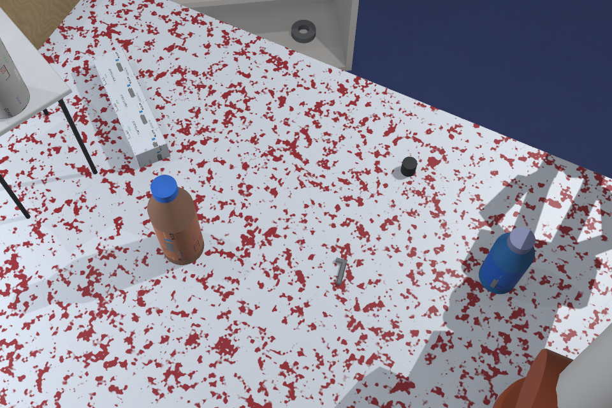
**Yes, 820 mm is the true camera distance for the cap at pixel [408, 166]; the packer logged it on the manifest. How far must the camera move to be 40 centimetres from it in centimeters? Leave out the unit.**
42

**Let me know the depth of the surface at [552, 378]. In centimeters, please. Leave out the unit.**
59

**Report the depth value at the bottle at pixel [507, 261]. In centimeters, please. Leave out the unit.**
70.9

